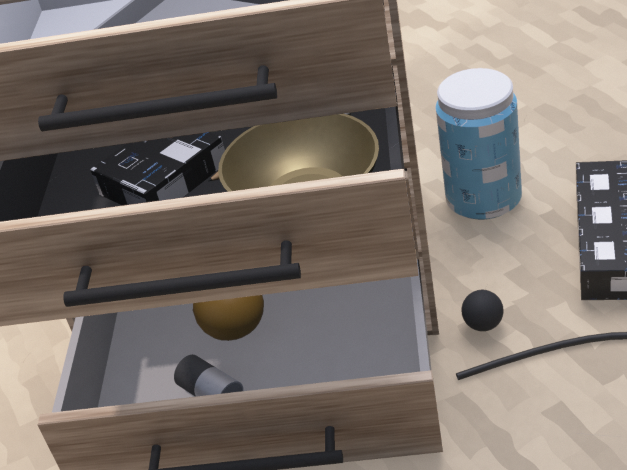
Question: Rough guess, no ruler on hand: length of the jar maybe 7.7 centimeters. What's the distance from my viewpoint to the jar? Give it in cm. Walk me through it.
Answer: Actual size ≈ 16.0 cm
Opposite edges: (474, 68), (482, 219)
Size in pixels = √((482 - 474)² + (219 - 68)²) = 151 px
Focal length ≈ 1070 px
Distance from the camera = focal length · actual size / size in pixels = 1070 · 16.0 / 151 = 113.4 cm
